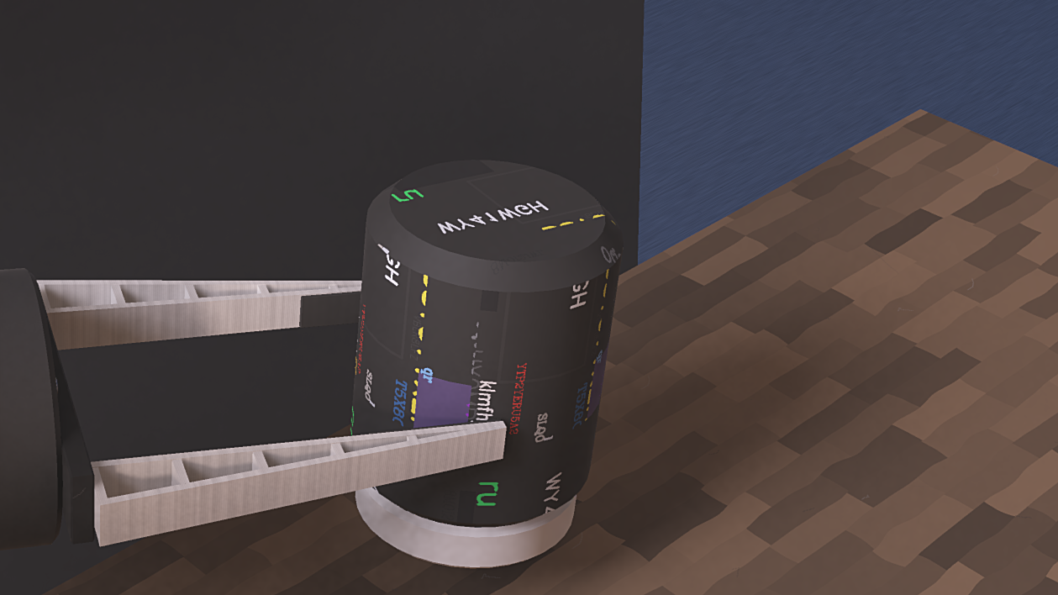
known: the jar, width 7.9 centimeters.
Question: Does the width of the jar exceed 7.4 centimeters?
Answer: Yes.

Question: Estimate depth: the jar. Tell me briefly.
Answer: The camera is 61.4 centimeters from the jar.

